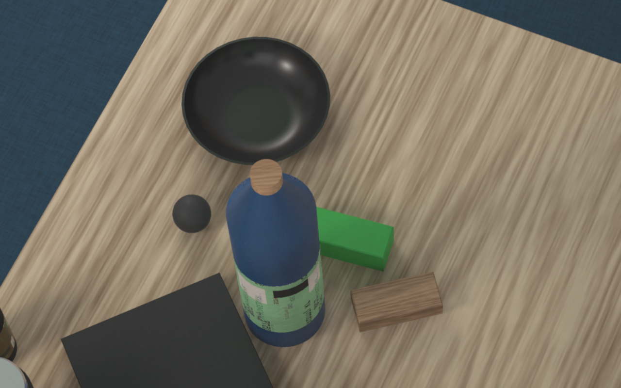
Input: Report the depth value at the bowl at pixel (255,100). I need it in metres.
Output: 2.08 m
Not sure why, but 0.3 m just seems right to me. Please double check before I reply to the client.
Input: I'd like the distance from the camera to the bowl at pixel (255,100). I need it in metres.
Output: 2.08 m
